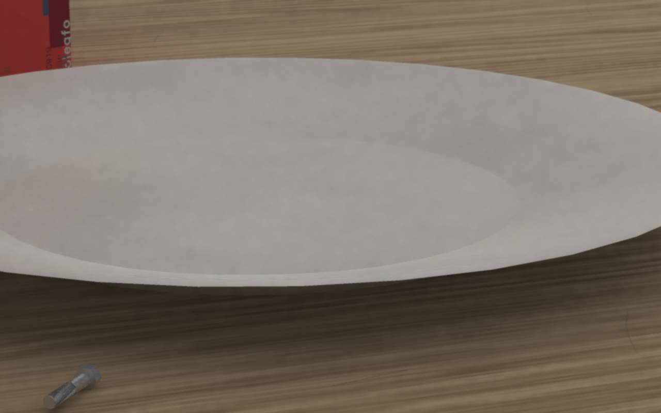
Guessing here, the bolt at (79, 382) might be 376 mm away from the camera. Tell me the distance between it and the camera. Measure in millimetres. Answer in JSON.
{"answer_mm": 418}
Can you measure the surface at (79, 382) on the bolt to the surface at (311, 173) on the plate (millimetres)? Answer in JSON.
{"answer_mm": 176}
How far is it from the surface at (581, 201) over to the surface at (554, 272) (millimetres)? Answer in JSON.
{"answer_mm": 34}
